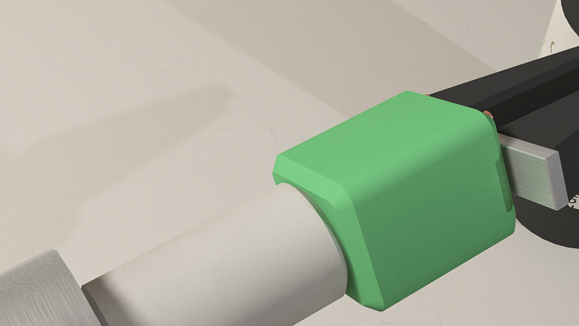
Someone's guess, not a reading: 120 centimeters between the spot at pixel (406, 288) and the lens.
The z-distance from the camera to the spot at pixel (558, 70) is 35 centimeters.
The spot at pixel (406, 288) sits 29 centimeters from the camera.
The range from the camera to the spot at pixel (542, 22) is 65.2 centimeters.
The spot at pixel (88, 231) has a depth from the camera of 54.7 centimeters.
